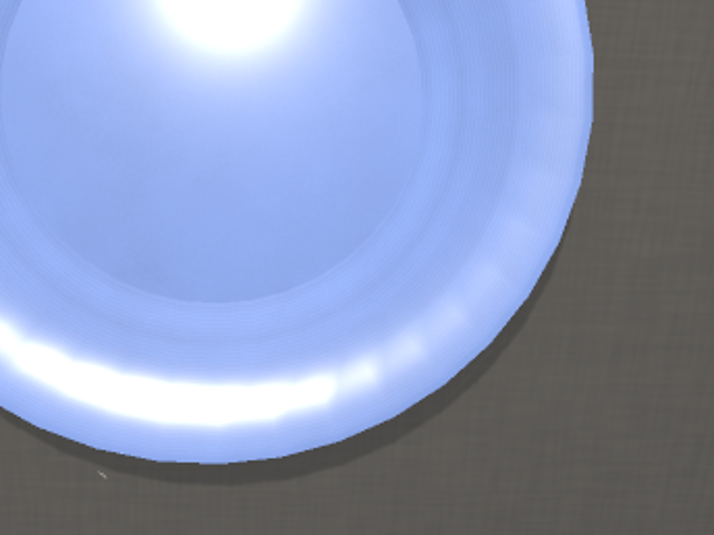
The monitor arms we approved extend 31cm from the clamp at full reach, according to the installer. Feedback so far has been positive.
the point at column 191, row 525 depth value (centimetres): 32
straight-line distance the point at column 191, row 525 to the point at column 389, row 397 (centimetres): 8
